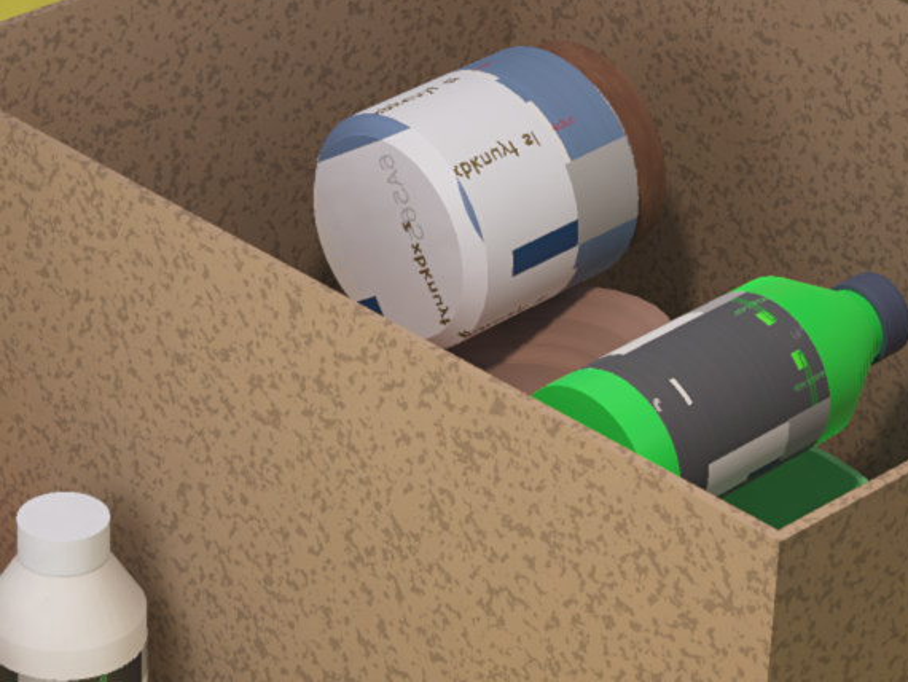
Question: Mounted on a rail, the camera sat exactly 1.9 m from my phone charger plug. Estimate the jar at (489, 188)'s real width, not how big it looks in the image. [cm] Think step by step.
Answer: Depth ≈ 137.1 cm
Edge pixels: (437, 78), (542, 300)
Apparent span = sqrt((542 - 437)^2 + (300 - 78)^2) = 246 px
Focal length ≈ 3920 px
True span = depth * apparent span / focal length = 137.1 * 246 / 3920 = 8.6 cm
